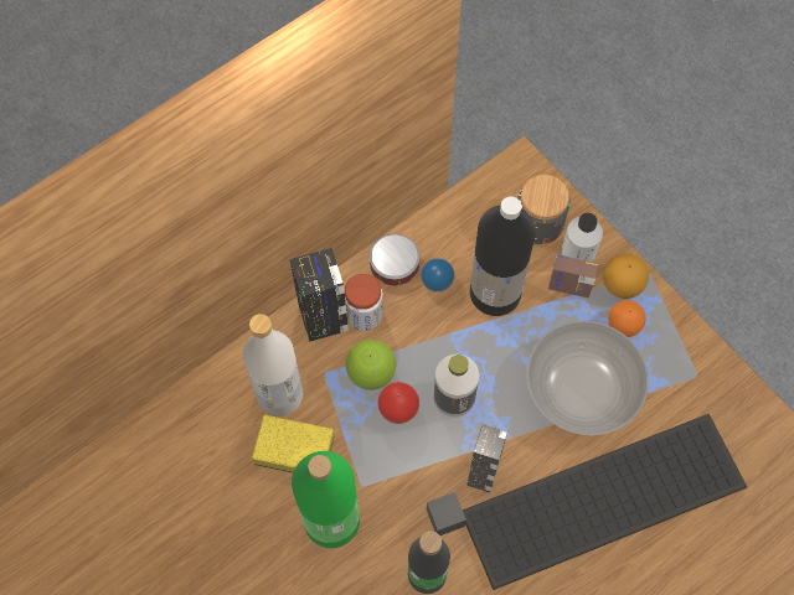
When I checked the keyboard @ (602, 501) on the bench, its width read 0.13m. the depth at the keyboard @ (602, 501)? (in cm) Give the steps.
Actual size ≈ 13.0 cm (your figure)
Opposite edges: (588, 460), (619, 538)
Size in pixels = √((619 − 588)² + (538 − 460)²) = 84 px
Focal length ≈ 1190 px
Distance = focal length × actual size ÷ size in pixels = 1190 × 13.0 ÷ 84 = 184.2 cm
